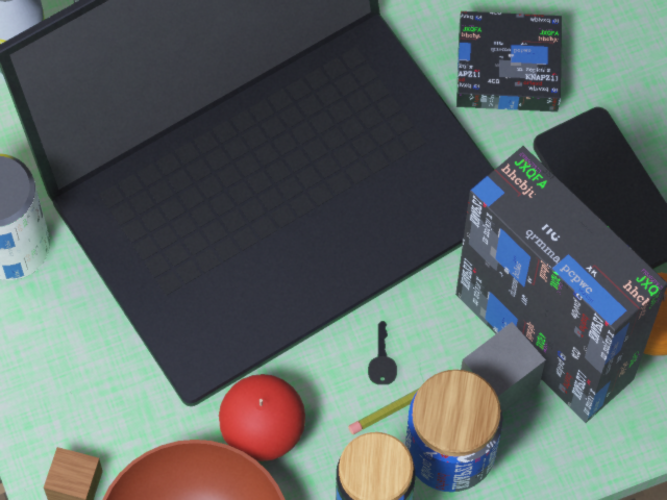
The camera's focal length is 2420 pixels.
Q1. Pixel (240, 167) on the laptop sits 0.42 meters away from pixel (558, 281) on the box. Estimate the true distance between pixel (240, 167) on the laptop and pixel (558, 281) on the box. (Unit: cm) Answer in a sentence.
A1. Measured in 3D, the distance from pixel (240, 167) on the laptop to pixel (558, 281) on the box is 42 centimetres.

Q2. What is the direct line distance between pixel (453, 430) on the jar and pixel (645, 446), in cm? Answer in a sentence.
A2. The straight-line distance between pixel (453, 430) on the jar and pixel (645, 446) is 22 centimetres.

